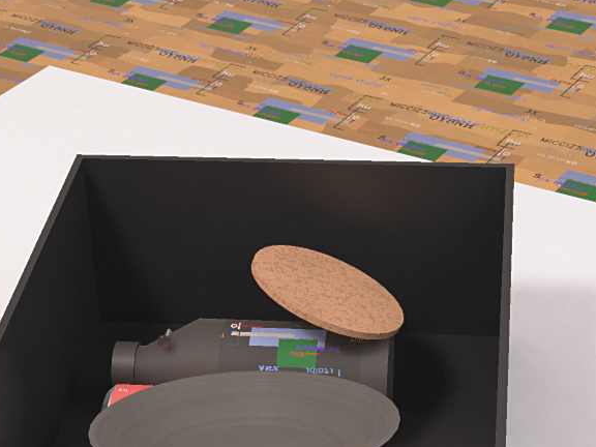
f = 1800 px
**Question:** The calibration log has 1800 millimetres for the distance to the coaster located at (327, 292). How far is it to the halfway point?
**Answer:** 900 millimetres

